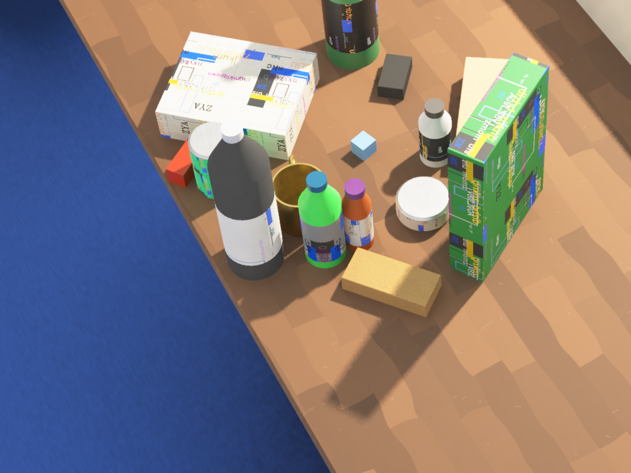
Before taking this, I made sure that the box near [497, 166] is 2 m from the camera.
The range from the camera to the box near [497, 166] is 2 m.
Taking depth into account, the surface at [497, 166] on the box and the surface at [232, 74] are 0.5 m apart.
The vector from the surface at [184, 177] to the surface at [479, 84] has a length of 0.4 m.
